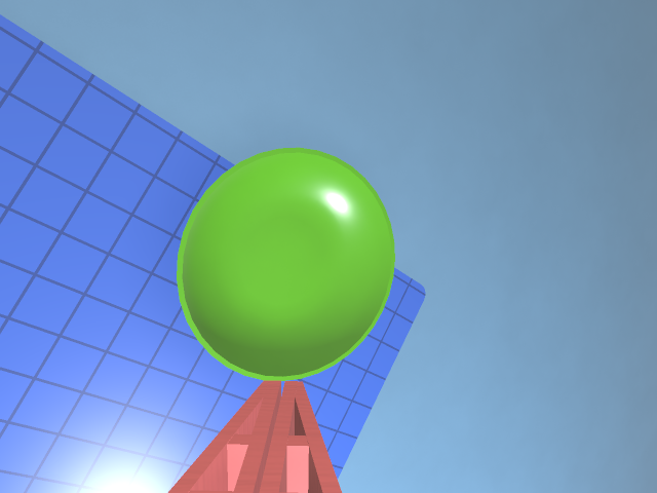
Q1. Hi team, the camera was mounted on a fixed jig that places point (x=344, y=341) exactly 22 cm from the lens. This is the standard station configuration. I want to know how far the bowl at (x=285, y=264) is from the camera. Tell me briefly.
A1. In camera coordinates, the bowl at (x=285, y=264) has a depth of 21.5 cm.

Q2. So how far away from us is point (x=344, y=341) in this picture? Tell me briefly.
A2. Point (x=344, y=341) sits 22 cm from the camera.

